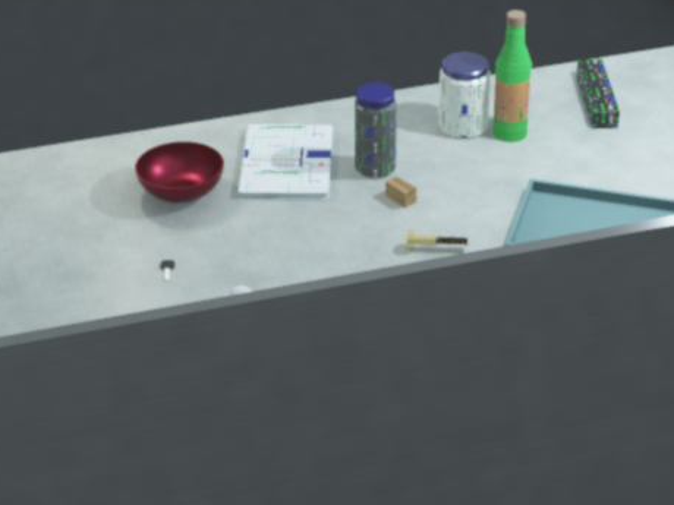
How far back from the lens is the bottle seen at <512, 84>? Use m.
2.9 m
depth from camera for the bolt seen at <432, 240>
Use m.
2.7 m
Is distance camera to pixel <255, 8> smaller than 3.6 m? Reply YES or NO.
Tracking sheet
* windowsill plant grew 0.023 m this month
NO
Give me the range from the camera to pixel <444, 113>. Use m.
2.9 m
